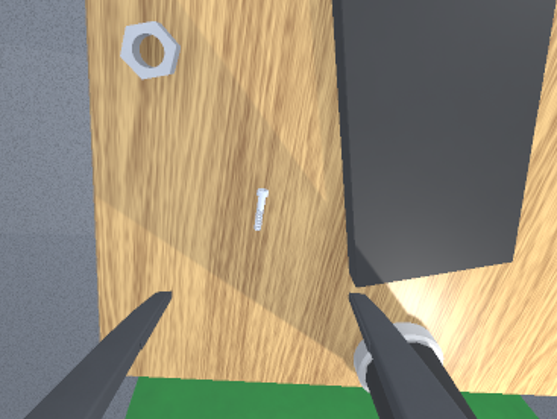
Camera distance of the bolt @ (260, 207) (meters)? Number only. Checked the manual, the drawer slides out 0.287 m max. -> 0.274
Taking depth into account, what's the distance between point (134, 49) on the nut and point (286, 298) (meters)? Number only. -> 0.243
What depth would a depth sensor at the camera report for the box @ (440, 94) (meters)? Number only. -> 0.233
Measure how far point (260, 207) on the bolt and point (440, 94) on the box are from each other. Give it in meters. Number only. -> 0.156
